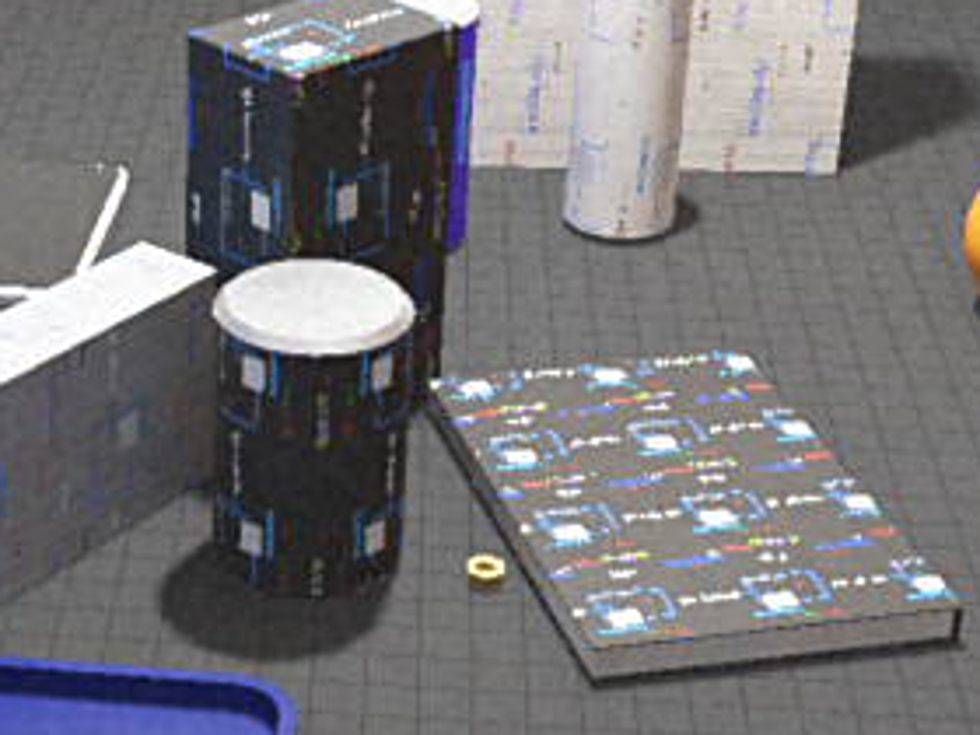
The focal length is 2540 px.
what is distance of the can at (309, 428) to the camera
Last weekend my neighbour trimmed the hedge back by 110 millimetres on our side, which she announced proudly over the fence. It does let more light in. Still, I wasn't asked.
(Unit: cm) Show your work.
True size: about 12.6 cm
Edge pixels: (308, 597), (314, 261)
Size in pixels = sqrt((314 - 308)^2 + (597 - 261)^2) = 336 px
Distance from the camera = focal length * true size / size in pixels = 2540 * 12.6 / 336 = 95.2 cm
